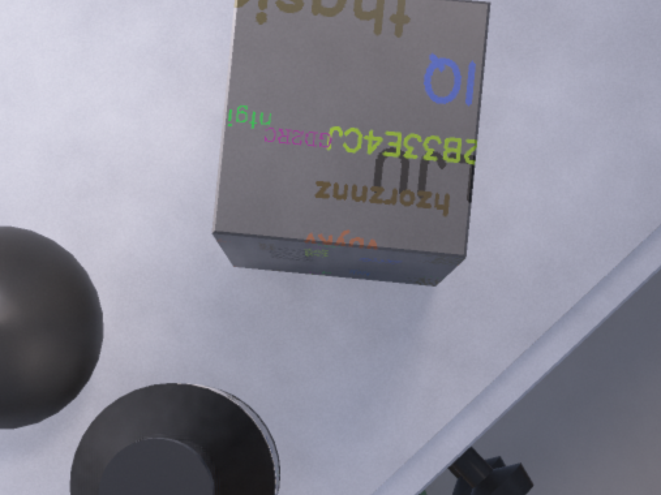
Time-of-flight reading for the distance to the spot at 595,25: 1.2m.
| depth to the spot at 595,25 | 1.2m. |
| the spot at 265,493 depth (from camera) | 1.025m. |
